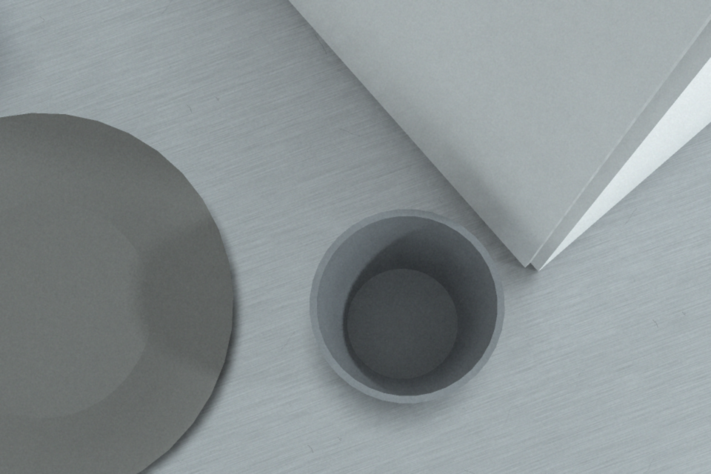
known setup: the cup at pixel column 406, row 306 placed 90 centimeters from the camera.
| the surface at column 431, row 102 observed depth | 80.1 centimeters |
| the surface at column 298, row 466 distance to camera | 89.3 centimeters |
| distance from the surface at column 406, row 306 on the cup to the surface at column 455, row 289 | 2.8 centimeters |
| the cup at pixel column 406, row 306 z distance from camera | 90 centimeters |
